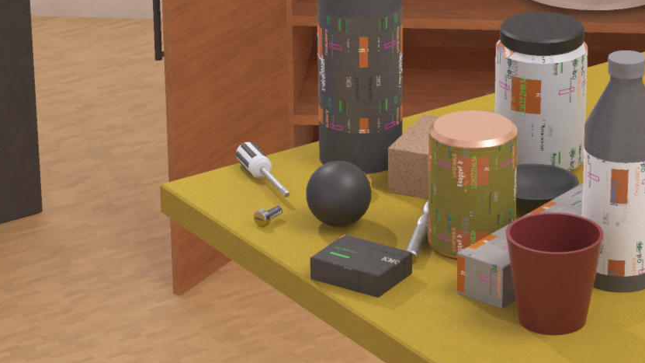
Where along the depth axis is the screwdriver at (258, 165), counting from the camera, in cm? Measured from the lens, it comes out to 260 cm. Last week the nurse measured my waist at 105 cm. 260
